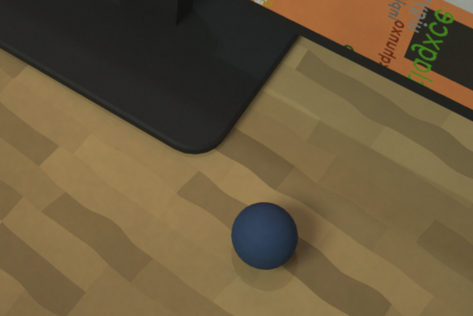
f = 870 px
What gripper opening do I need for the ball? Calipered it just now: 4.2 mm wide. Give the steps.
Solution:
4.2 mm can't be right, so I'll go by the picture.
Distance ≈ 55.1 cm
Endpoints: (231, 235), (297, 235)
Span in pixels = 297 - 231 = 66 px
Real span = distance × span in pixels / focal length = 55.1 × 66 / 870 = 4.2 cm
